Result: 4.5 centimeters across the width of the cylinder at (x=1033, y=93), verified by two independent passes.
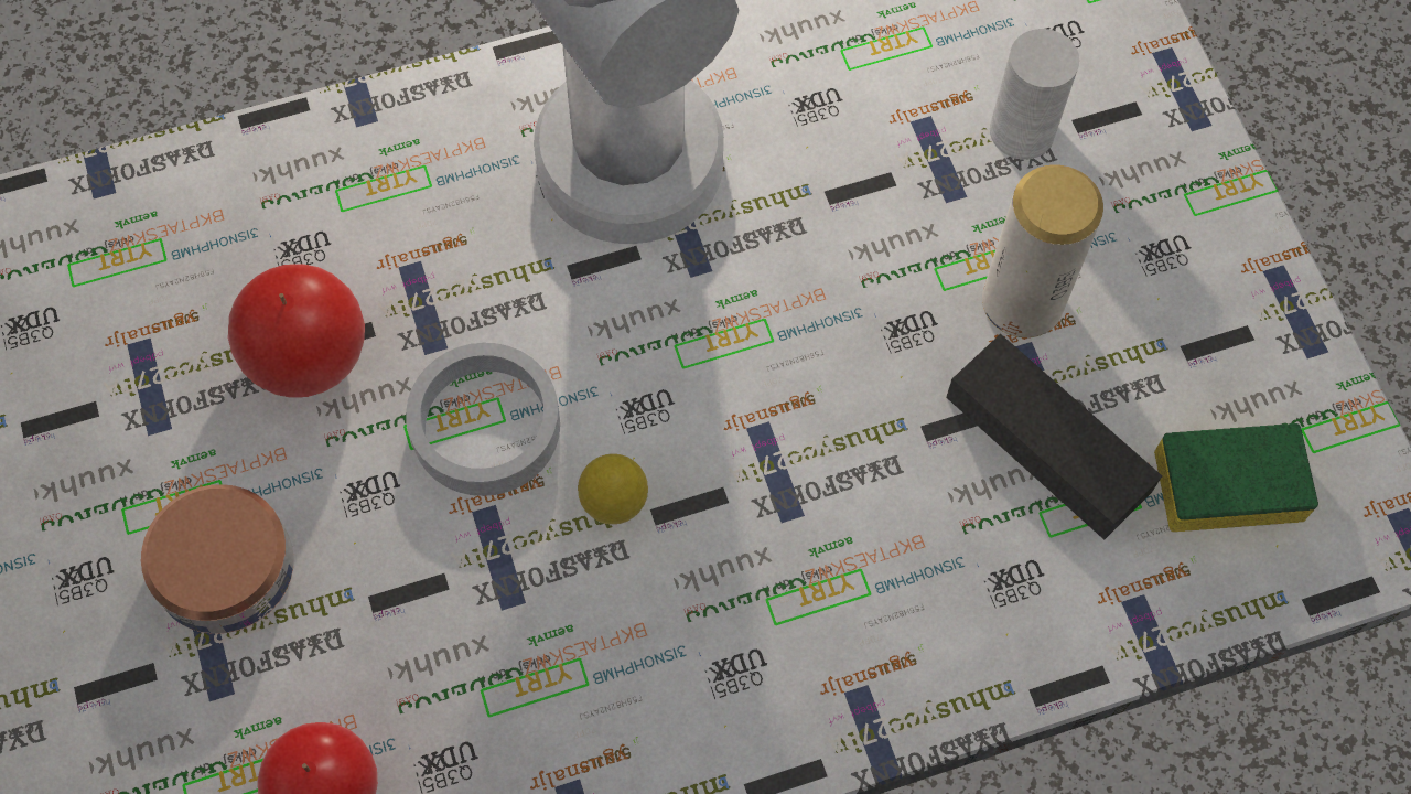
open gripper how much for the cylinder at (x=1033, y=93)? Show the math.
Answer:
True size ≈ 4.5 cm, as given
Answer: 4.5 cm
